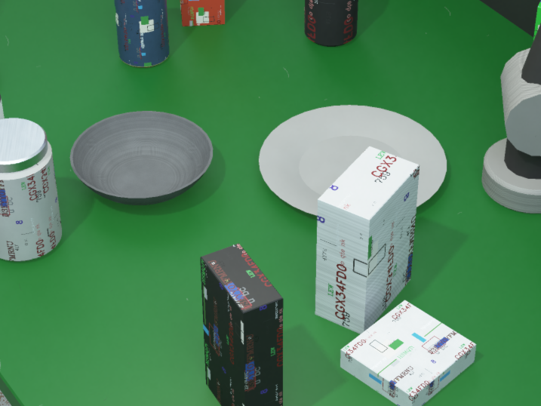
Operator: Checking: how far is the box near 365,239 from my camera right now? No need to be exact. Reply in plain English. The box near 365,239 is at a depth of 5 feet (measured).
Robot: That's given as 5 feet.
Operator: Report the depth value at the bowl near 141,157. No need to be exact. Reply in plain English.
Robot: 6 feet from the camera.
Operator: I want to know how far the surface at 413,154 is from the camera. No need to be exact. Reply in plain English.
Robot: The depth is 6 feet.
